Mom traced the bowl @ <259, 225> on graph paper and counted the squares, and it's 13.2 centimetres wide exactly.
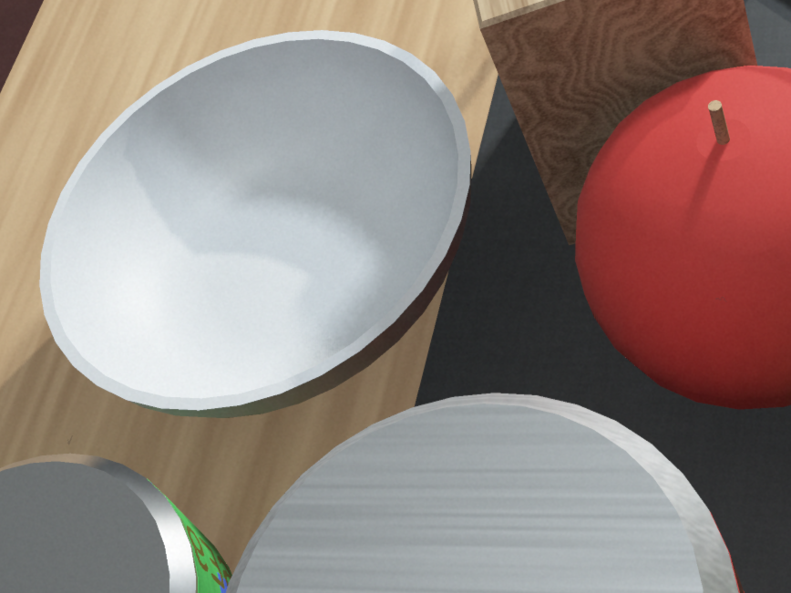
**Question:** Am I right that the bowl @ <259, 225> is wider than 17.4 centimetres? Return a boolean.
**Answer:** false

